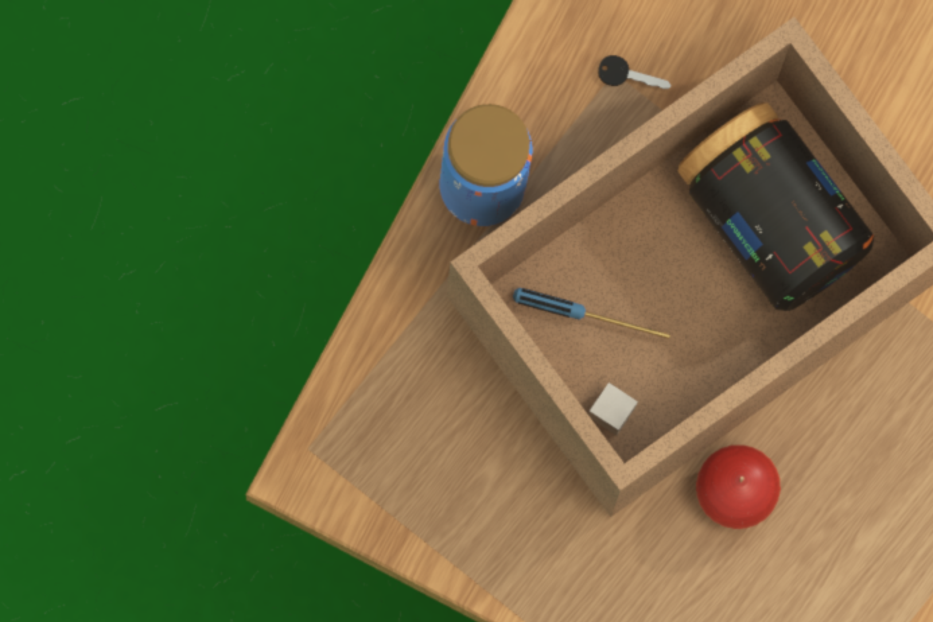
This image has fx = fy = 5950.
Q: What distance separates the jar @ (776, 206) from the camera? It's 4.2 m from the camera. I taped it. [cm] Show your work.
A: Depth = 420.0 cm, as given
There's nothing to calculate: the depth is 420.0 cm.
